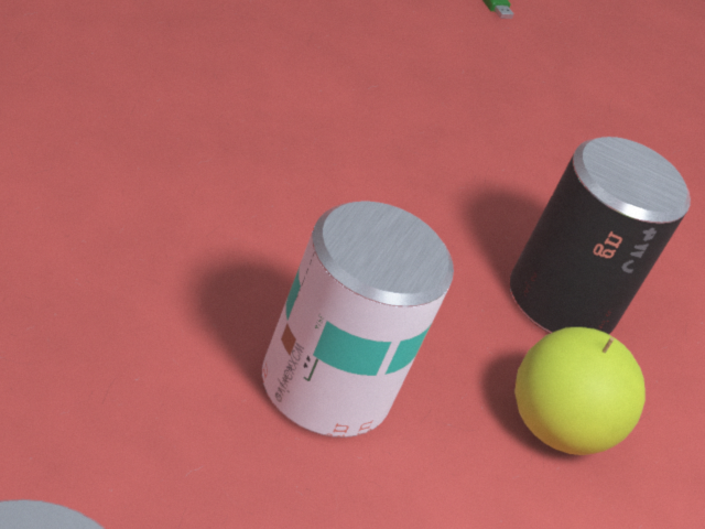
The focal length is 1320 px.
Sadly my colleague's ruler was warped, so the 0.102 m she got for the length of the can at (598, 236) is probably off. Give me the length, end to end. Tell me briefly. 0.126 m.
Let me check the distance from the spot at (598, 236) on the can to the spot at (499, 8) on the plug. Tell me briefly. Somewhere around 0.376 m.
